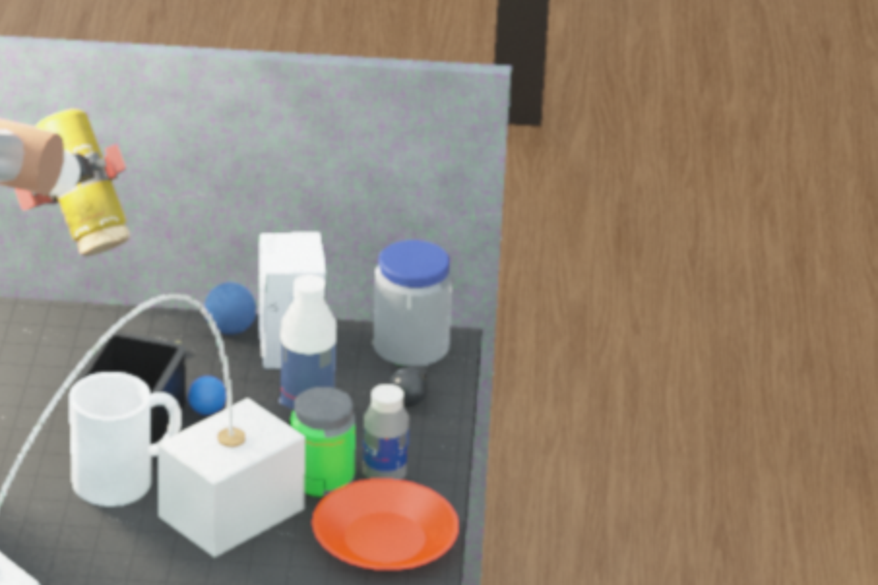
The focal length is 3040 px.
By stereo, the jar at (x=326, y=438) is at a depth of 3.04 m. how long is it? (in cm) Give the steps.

Distance = 304.0 cm (your figure)
Endpoints: (323, 388), (323, 496)
Apparent size = 496 - 388 = 108 px
True size = distance * apparent size / focal length = 304.0 * 108 / 3040 = 10.8 cm
